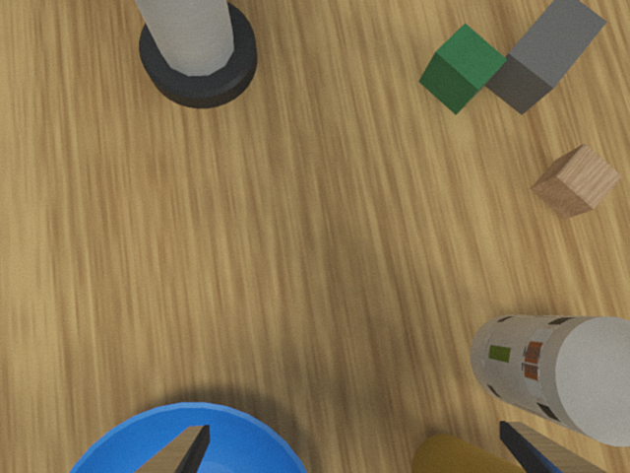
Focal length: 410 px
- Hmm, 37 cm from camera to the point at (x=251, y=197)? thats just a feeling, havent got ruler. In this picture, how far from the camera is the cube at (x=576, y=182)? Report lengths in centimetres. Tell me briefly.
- About 30 cm.
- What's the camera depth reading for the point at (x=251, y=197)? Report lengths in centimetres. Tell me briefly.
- Depth: 32 cm.
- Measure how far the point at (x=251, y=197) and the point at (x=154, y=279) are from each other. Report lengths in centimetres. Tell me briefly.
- About 9.4 cm.
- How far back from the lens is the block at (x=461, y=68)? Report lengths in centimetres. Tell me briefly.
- Somewhere near 30.6 cm.
